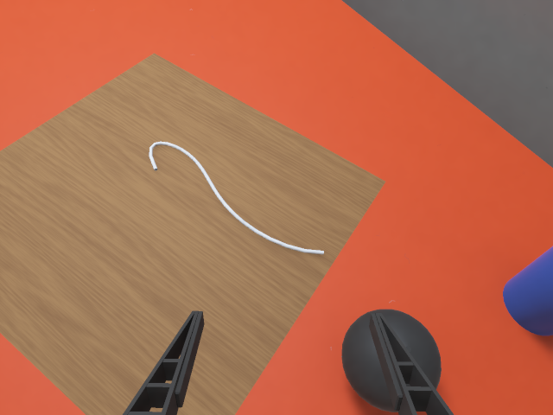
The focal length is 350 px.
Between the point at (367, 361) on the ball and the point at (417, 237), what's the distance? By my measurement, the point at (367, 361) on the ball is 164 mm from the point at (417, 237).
164 mm.

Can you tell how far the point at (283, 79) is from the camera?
About 466 mm.

